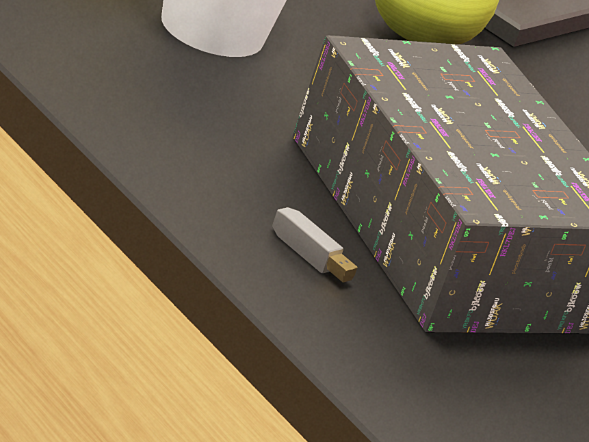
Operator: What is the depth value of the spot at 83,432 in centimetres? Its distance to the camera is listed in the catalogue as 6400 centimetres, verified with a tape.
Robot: I think there's been a mix-up: it looks like 232.2 centimetres, not 6400 centimetres.
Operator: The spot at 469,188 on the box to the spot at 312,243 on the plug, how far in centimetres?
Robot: about 7.9 centimetres
